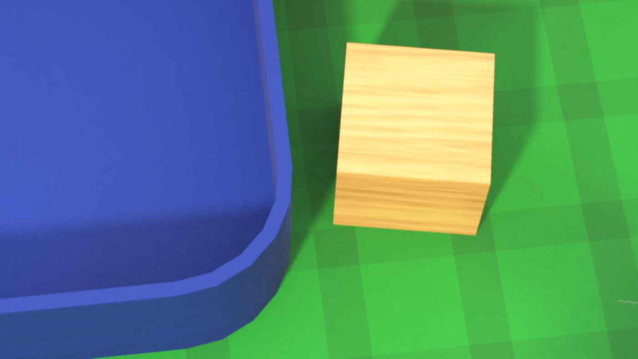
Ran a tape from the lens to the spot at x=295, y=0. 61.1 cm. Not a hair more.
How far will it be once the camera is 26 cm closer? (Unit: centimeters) Going by the figure you gave, it's 35.1 cm.
